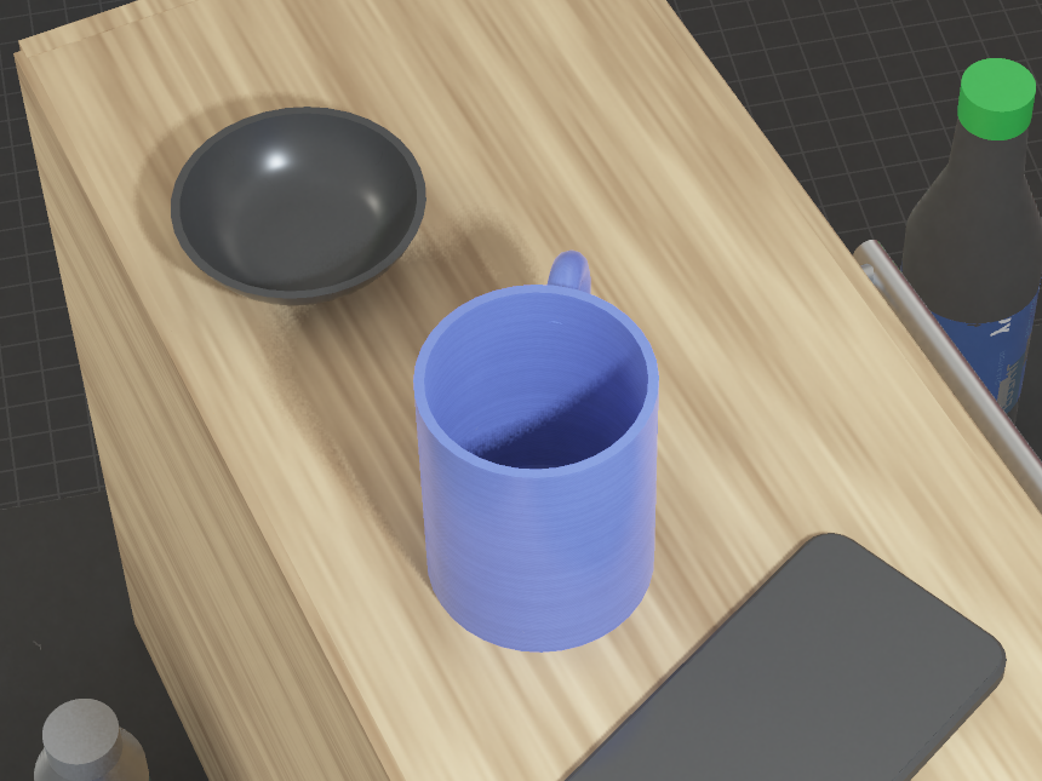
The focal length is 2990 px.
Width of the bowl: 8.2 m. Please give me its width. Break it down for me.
8.2 m can't be right, so I'll go by the picture.
Distance from the camera ≈ 96.7 cm
Endpoints: (171, 206), (424, 206)
Size in pixels = 424 − 171 = 253 px
True size = distance from the camera × size in pixels ÷ focal length = 96.7 × 253 ÷ 2990 = 8.2 cm
